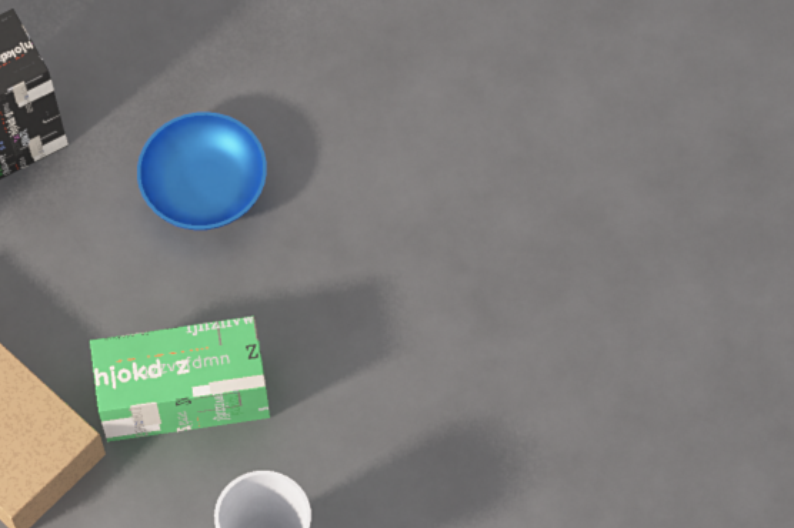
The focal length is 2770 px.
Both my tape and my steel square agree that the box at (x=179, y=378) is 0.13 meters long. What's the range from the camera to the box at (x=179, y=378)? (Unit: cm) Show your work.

Actual size = 13.0 cm (as stated)
Opposite edges: (96, 391), (261, 367)
Size in pixels = sqrt((261 - 96)**2 + (391 - 367)**2) = 167 px
Depth = focal length * actual size / size in pixels = 2770 * 13.0 / 167 = 215.6 cm
